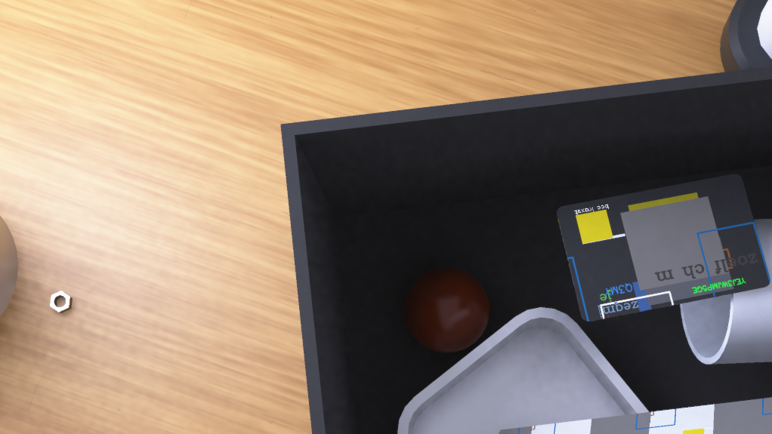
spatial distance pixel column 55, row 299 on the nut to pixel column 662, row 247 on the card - 32.1cm
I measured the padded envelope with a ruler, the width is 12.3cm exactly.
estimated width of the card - 5.3cm
